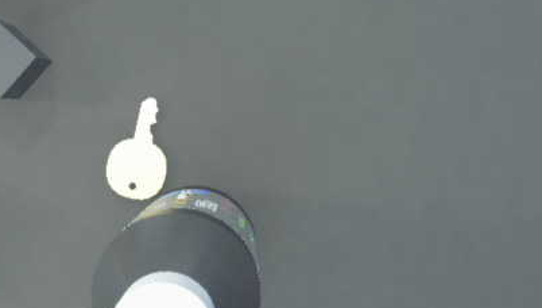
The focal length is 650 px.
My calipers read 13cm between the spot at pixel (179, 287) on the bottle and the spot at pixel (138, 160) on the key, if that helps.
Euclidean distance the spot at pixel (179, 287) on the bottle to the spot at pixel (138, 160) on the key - 13cm
